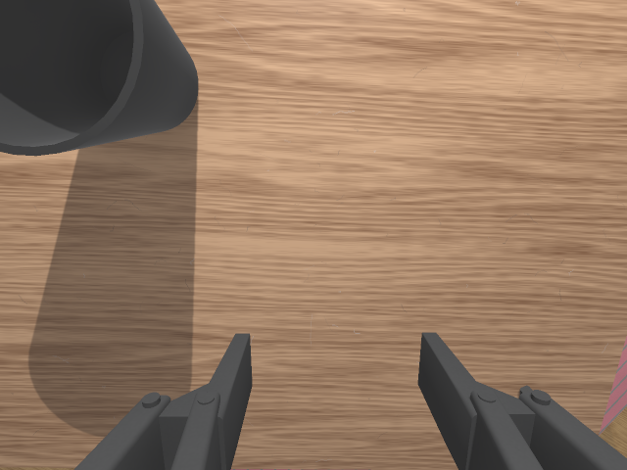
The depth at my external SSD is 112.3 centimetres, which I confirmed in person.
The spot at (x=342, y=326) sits 24.8 centimetres from the camera.
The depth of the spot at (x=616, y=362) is 26.1 centimetres.
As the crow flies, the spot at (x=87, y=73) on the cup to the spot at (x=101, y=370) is 19.8 centimetres.
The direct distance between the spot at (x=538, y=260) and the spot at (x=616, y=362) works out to 10.9 centimetres.
